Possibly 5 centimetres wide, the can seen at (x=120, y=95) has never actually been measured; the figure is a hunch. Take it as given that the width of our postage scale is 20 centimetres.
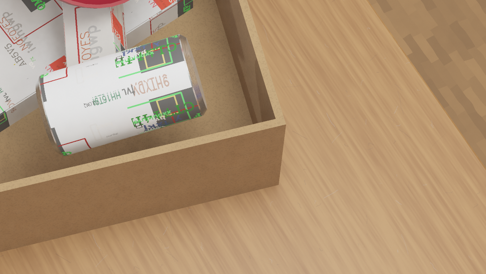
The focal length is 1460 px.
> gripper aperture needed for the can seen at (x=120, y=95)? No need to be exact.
6 centimetres
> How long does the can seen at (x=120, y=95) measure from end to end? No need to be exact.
About 12 centimetres.
